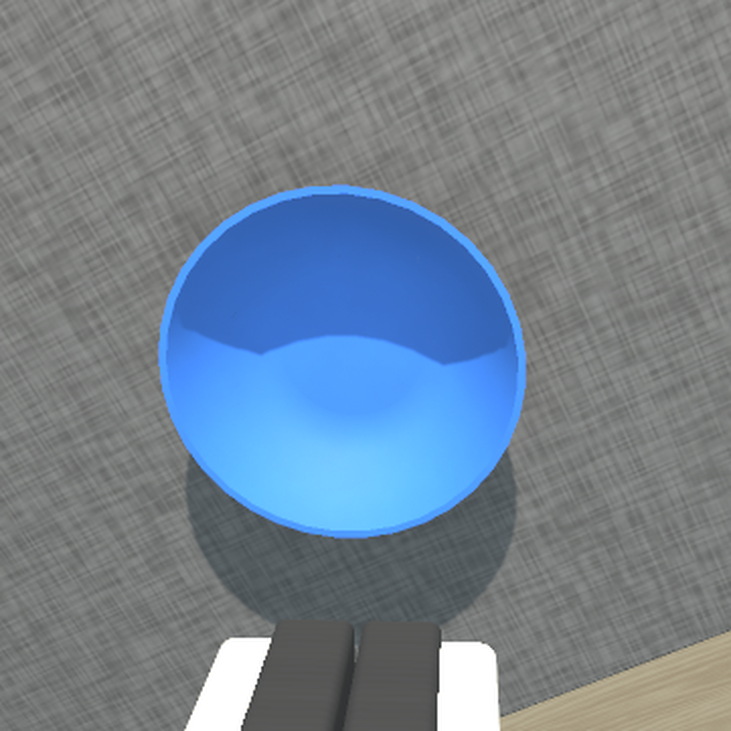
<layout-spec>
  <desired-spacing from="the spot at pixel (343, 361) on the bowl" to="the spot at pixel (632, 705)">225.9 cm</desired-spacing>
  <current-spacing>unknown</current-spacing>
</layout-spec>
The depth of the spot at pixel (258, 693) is 8.8 cm.
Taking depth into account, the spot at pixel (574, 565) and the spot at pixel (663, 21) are 23.4 cm apart.
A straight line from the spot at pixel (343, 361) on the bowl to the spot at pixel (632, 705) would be 126.7 cm long.
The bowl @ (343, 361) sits 44.3 cm from the camera.
